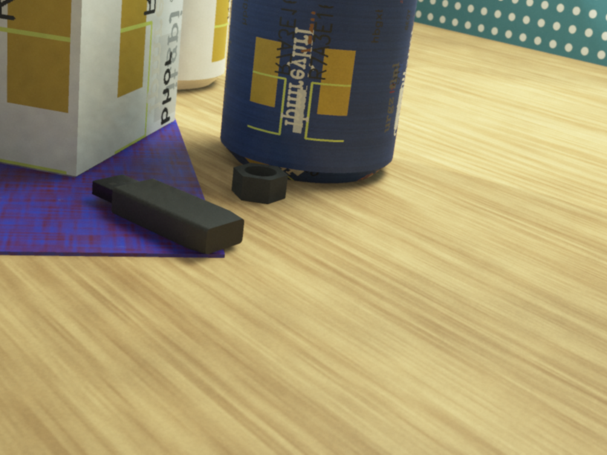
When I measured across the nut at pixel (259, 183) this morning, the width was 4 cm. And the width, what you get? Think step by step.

Real size = 4.0 cm (given)
There's nothing to calculate: the width is 4.0 cm.
